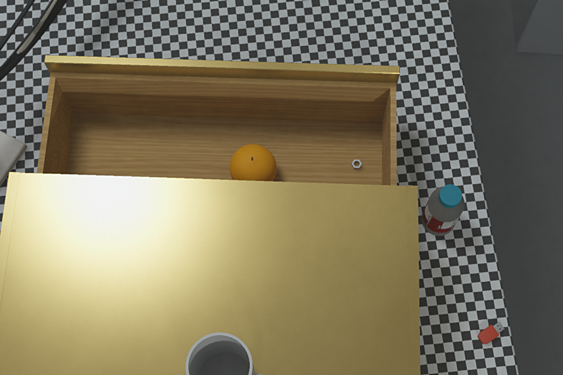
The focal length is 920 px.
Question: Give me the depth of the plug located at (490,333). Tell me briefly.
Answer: Roughly 1.28 m from the viewpoint.

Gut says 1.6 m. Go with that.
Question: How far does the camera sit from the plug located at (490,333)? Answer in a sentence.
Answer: I'd estimate 1.28 m.

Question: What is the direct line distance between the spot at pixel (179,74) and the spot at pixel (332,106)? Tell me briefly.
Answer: Looks like 0.23 m.

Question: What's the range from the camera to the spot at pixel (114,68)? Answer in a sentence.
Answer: The spot at pixel (114,68) sits about 1.26 m away.

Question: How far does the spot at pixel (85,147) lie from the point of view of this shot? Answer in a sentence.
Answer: It's about 1.37 m away.

